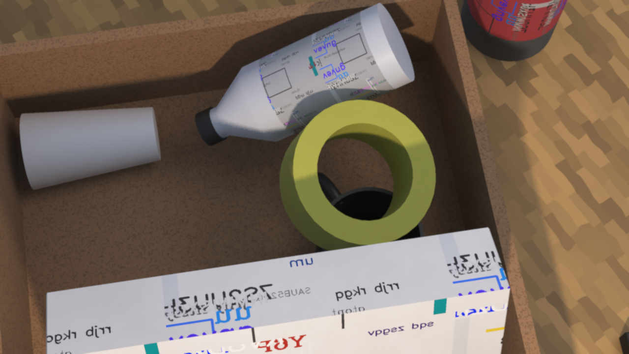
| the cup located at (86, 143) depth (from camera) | 0.965 m |
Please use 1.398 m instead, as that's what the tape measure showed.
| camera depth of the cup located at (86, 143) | 1.398 m |
